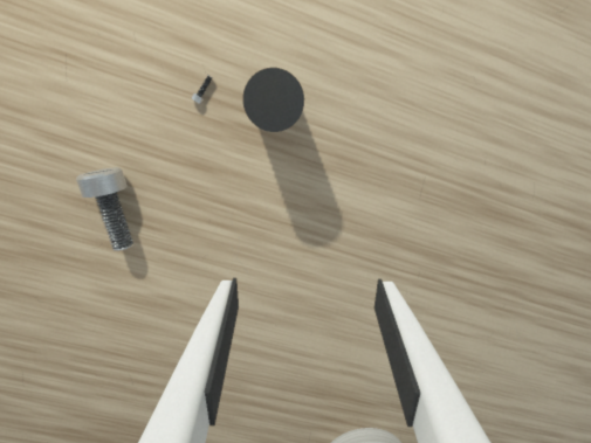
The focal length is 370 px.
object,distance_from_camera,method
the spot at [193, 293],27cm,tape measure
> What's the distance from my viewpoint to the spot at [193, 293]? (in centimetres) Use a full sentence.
Measured from the camera, the spot at [193, 293] is 27cm away.
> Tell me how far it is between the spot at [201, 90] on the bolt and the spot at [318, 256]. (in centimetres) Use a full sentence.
The vector from the spot at [201, 90] on the bolt to the spot at [318, 256] has a length of 13.4cm.
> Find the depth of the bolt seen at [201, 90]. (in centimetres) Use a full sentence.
Along the camera's viewing axis, the bolt seen at [201, 90] is 22.1cm out.
